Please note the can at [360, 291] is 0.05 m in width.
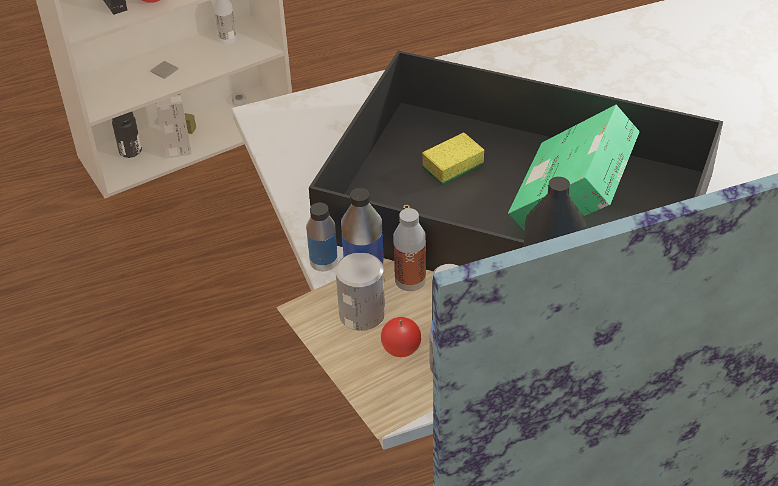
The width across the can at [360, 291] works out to 0.05 m.
